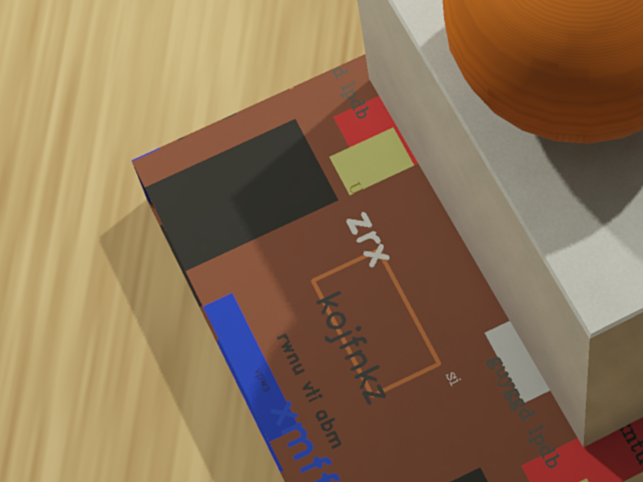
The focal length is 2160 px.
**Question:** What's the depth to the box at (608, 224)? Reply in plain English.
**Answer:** Its depth is about 53.9 cm.

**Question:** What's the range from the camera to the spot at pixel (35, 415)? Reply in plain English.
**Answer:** It's 65.4 cm away.

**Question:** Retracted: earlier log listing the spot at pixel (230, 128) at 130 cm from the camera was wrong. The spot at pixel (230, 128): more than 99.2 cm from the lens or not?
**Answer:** no

